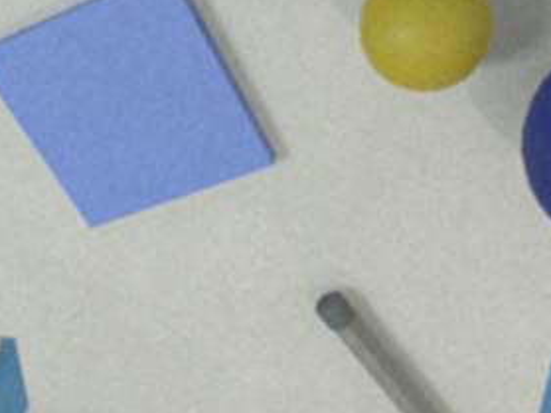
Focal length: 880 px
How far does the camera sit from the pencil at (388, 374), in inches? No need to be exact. 12 inches
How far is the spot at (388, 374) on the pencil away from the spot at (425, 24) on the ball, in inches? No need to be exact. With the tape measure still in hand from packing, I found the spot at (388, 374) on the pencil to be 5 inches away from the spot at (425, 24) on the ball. 5 inches
